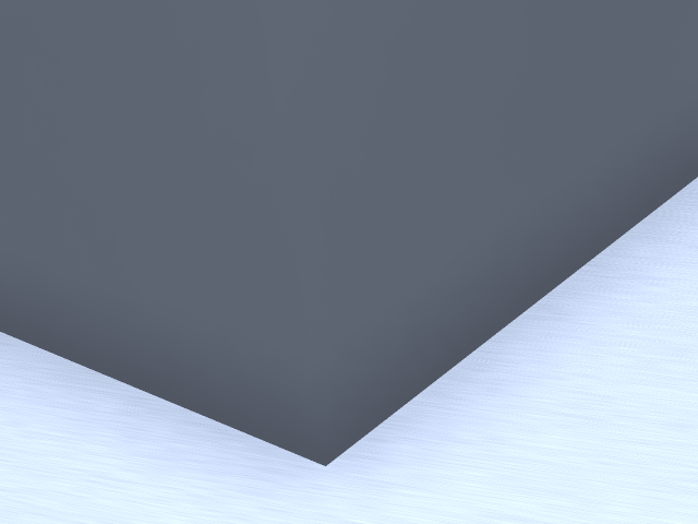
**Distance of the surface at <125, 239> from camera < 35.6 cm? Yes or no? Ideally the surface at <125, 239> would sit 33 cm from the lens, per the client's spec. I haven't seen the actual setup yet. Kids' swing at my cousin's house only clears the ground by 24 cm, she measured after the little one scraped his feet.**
No

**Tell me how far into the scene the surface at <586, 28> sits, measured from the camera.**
48.6 cm

